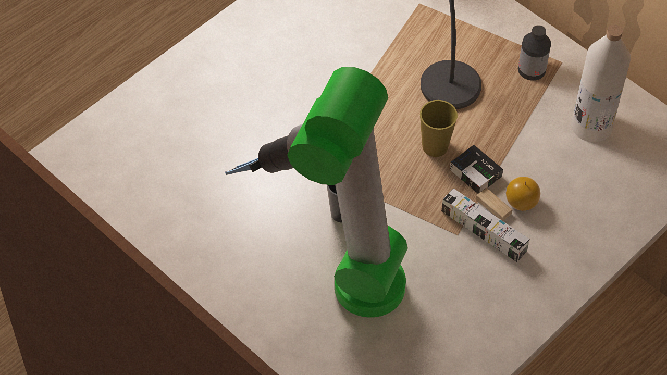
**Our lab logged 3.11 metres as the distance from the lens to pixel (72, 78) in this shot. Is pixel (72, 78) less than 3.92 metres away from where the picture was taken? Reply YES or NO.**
YES.

